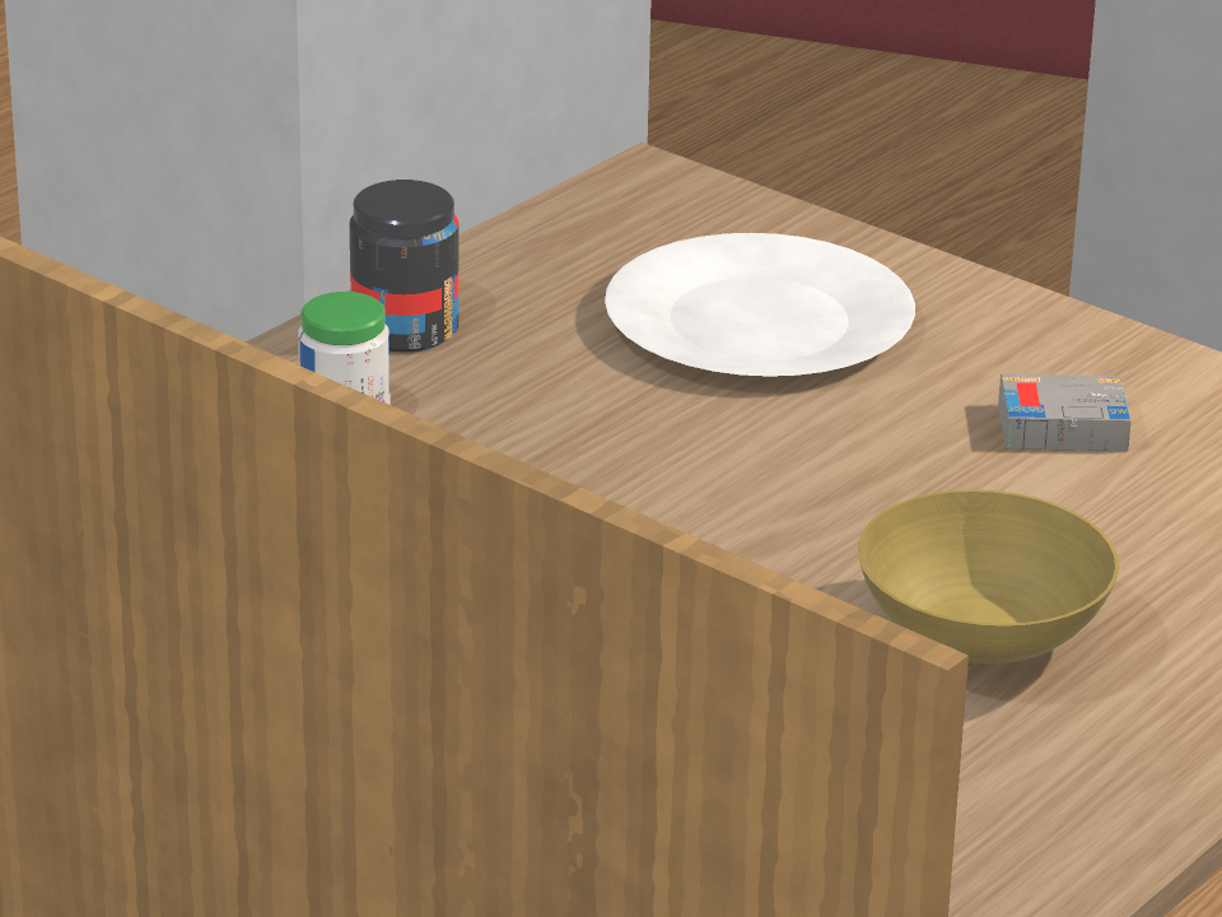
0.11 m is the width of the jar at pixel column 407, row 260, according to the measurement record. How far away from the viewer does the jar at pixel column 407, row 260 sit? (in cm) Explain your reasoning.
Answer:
Real span = 11.0 cm (from the question)
Edge pixels: (350, 267), (457, 264)
Apparent span = √((457 - 350)² + (267 - 264)²) = 107 px
Focal length ≈ 3660 px
Depth = focal length · real span / apparent span = 3660 · 11.0 / 107 = 376.3 cm
